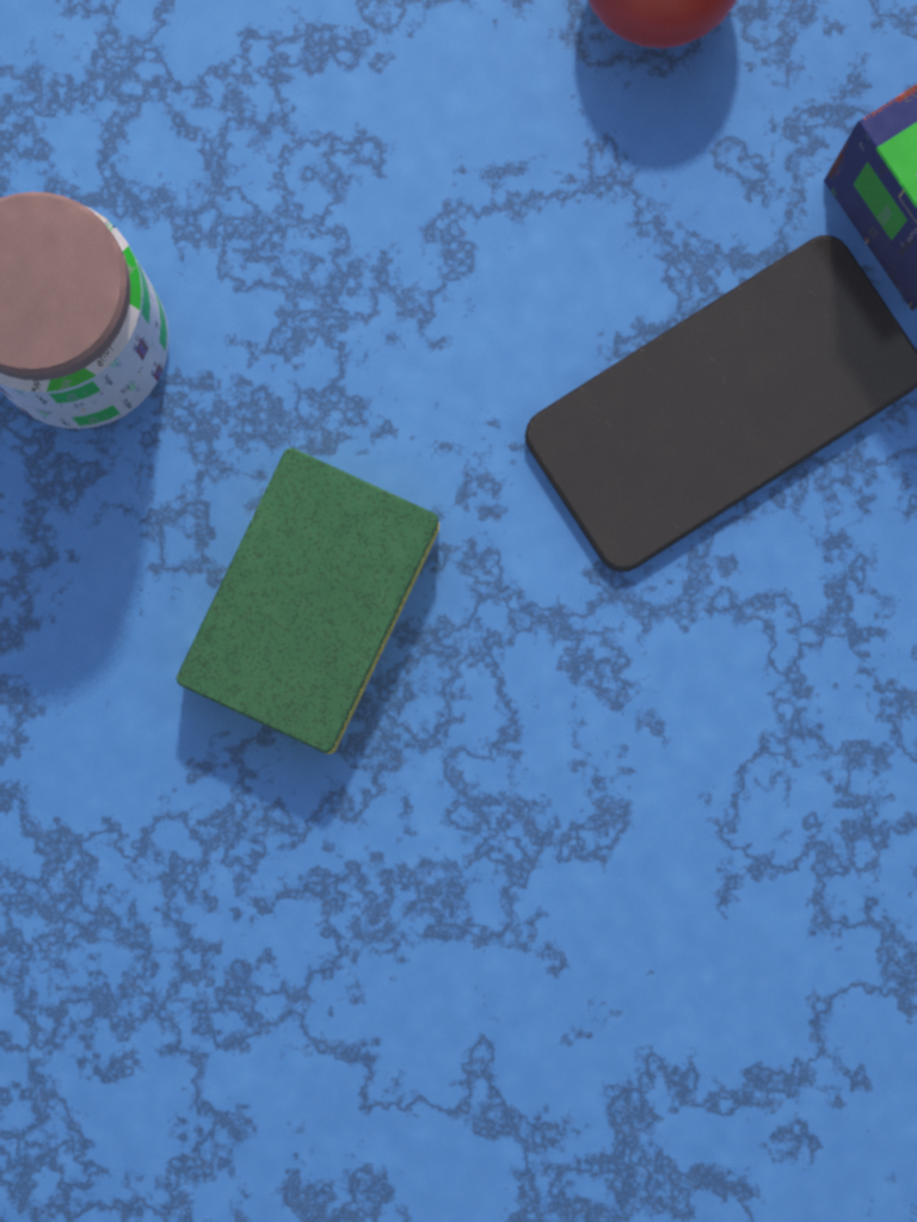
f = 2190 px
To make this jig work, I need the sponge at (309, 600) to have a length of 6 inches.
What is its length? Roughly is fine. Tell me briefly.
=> It's 4 inches long.
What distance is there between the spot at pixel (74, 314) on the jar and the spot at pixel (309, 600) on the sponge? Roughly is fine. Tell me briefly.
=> roughly 6 inches
